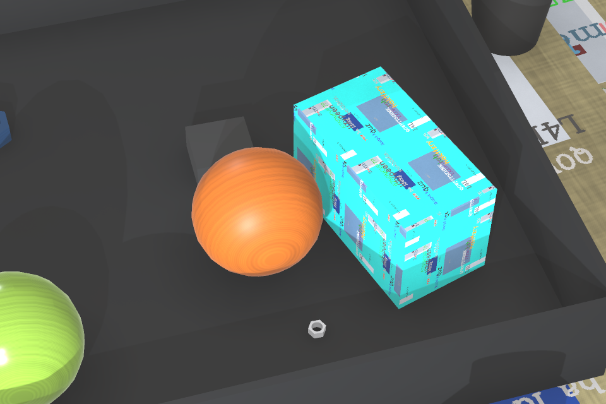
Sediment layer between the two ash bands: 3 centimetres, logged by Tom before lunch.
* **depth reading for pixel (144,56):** 104 centimetres
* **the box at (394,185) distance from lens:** 87 centimetres
